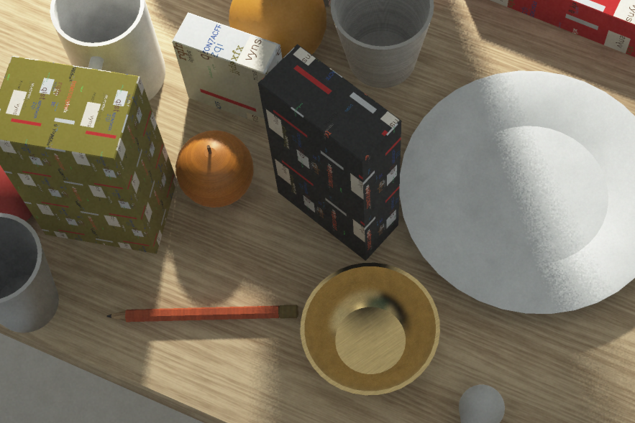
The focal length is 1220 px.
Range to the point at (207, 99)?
Approximately 99.3 cm.

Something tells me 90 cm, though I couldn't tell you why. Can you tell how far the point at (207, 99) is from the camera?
Approximately 99.3 cm.

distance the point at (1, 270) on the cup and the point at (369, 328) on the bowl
Approximately 28 cm.

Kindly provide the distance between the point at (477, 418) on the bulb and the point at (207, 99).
Approximately 34 cm.

